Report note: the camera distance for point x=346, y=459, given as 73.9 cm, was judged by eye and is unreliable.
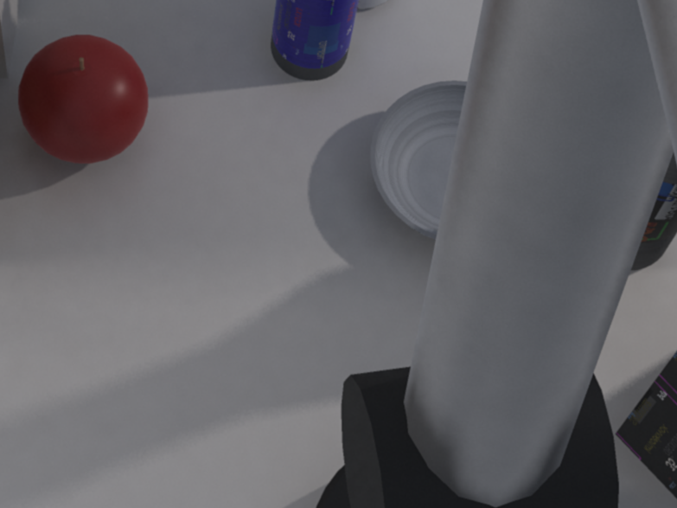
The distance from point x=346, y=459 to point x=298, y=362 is 17.5 cm.
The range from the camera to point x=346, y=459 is 85.4 cm.
